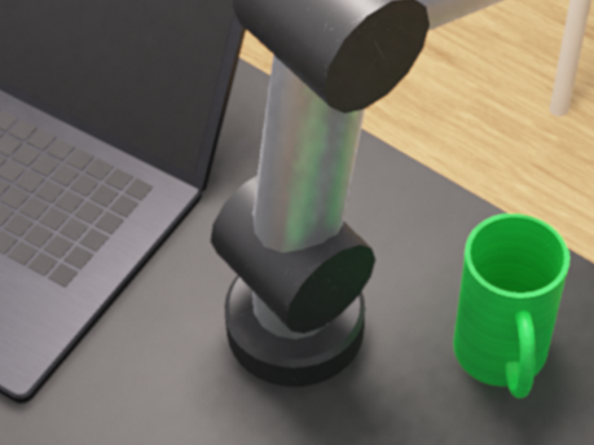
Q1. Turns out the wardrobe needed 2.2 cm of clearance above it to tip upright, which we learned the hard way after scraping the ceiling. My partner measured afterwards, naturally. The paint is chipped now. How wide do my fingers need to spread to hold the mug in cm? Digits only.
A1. 6.6

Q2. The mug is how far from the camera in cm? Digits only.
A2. 94.3

